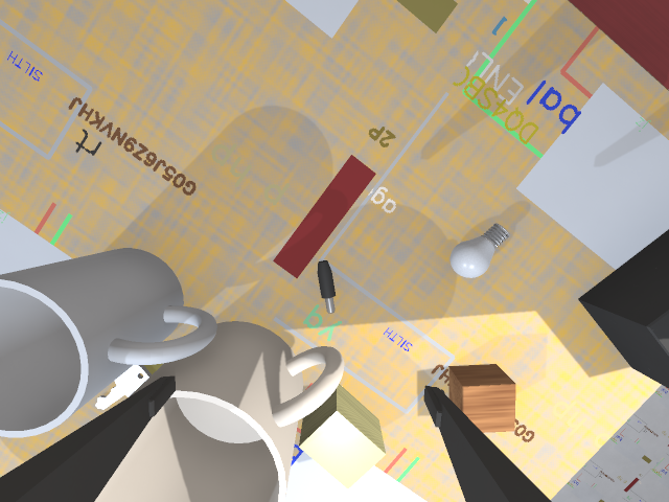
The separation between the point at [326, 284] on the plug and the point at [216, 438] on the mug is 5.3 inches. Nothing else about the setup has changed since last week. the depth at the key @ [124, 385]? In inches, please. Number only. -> 9
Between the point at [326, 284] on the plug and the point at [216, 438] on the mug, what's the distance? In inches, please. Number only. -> 5.3
